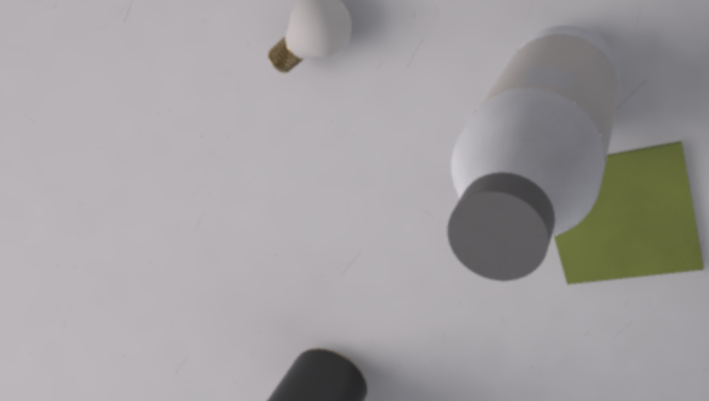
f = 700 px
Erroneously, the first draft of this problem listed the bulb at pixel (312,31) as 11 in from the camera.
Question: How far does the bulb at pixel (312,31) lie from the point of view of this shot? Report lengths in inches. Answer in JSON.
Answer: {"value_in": 12.6}

